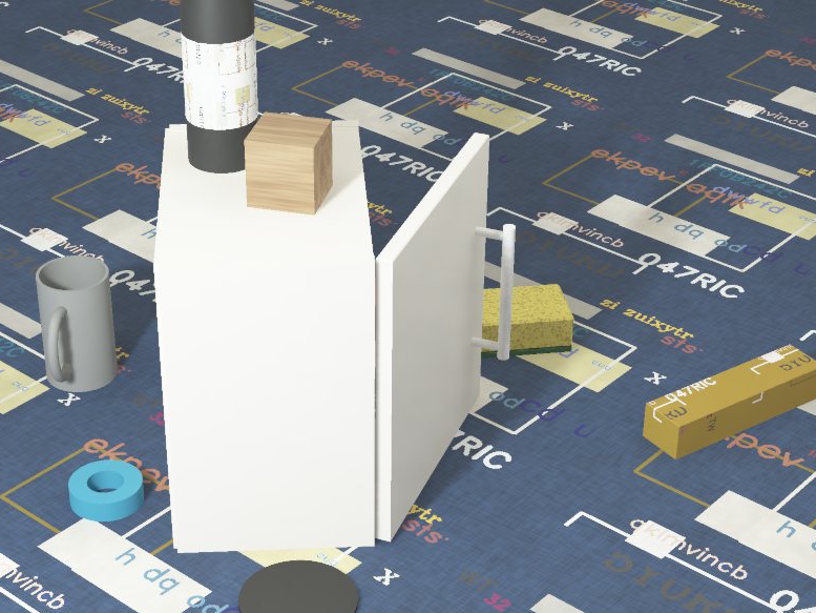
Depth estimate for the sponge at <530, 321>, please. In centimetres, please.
178
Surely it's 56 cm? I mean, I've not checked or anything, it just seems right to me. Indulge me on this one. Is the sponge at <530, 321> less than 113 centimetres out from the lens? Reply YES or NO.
NO
